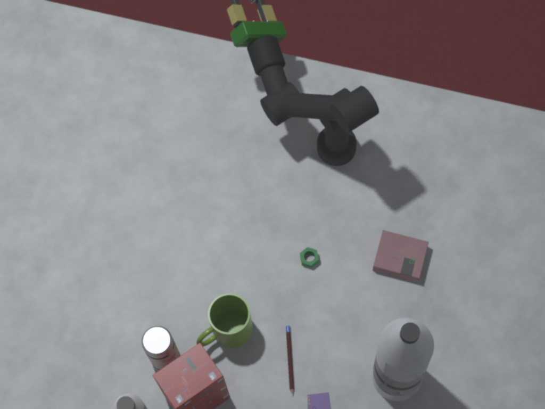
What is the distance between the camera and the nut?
213 cm.
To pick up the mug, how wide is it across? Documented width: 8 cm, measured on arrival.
8 cm.
